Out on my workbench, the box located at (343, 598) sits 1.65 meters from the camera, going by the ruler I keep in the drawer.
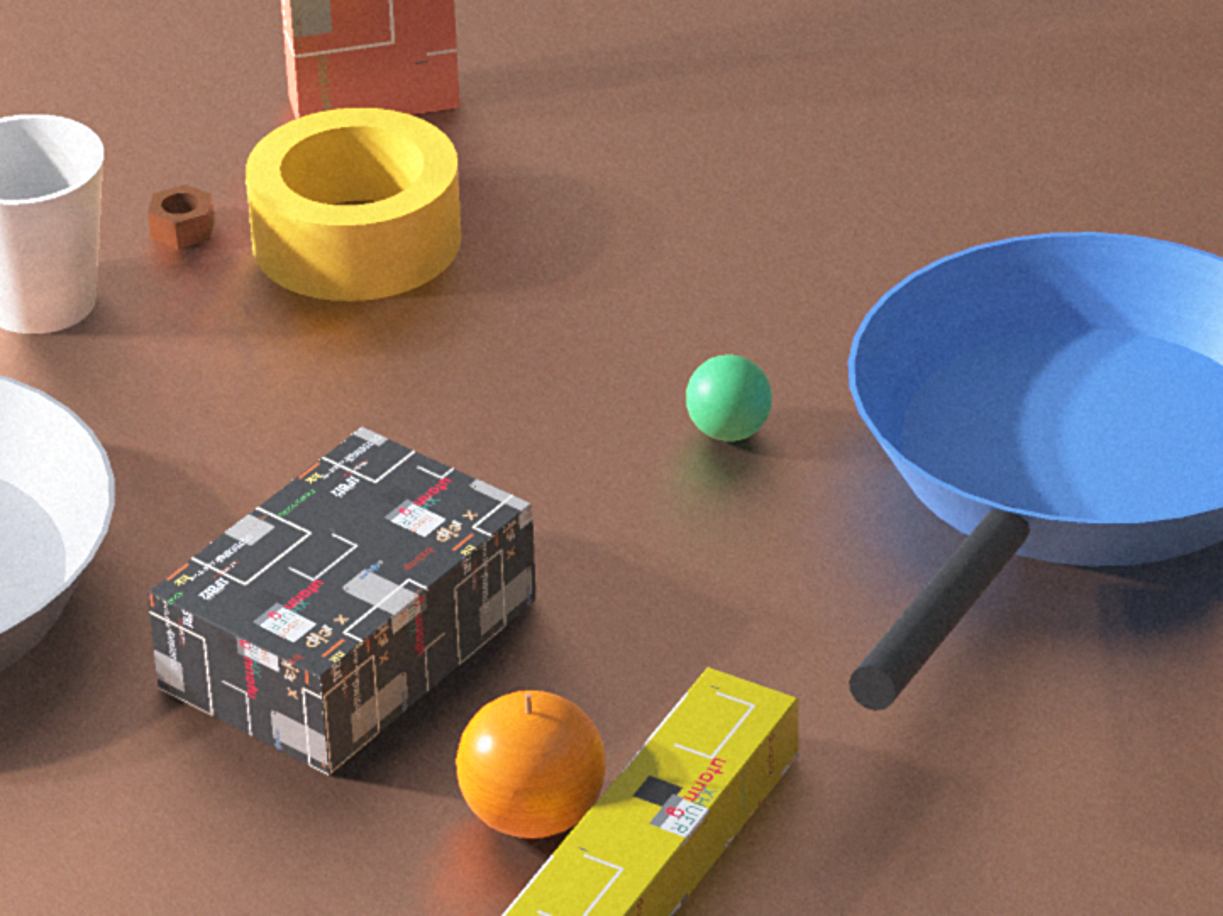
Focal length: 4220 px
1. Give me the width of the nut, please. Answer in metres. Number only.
0.03
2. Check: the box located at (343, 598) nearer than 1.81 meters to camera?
yes
